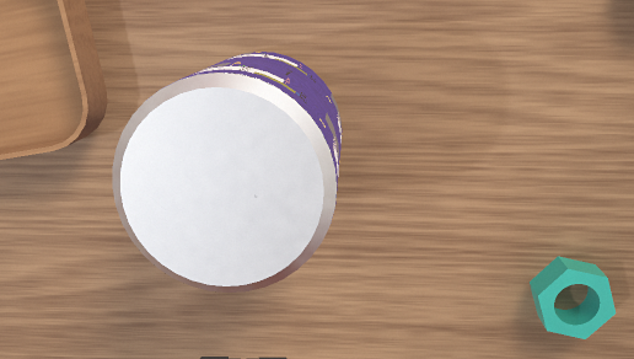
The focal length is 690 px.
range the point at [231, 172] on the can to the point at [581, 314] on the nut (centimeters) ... 20.2
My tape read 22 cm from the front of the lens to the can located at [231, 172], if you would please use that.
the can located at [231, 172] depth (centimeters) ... 22
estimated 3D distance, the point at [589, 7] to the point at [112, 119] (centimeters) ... 22.3
